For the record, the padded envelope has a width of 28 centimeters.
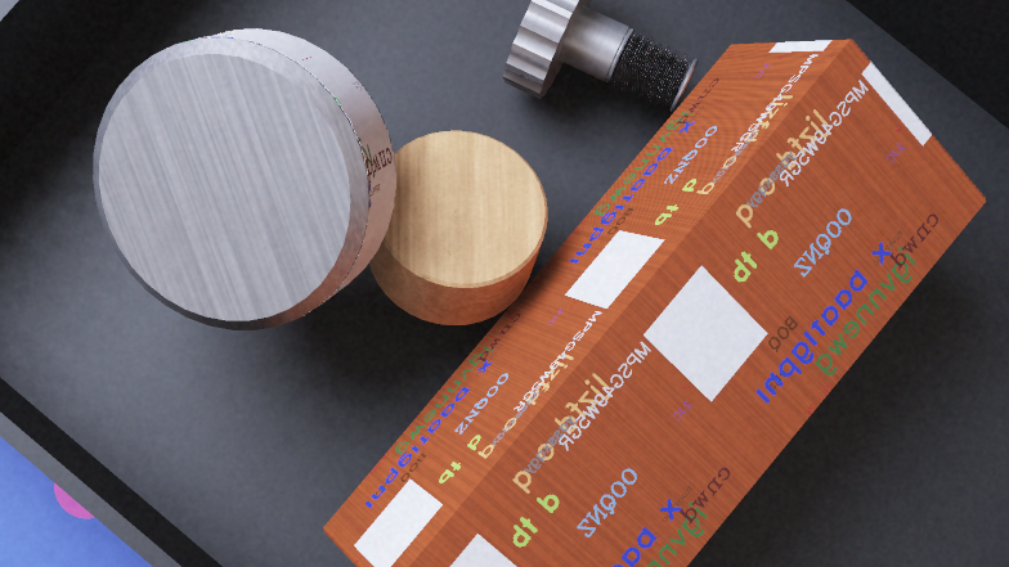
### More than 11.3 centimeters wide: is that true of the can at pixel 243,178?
No.

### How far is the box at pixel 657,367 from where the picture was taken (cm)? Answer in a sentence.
The camera is 44.5 centimeters from the box at pixel 657,367.

